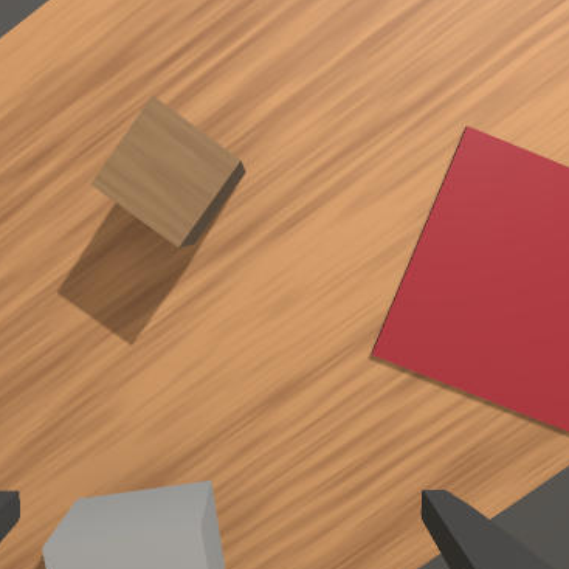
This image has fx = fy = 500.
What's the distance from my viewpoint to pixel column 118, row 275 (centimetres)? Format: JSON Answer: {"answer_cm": 22.4}
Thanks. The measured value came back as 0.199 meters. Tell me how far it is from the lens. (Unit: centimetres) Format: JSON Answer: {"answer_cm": 19.9}
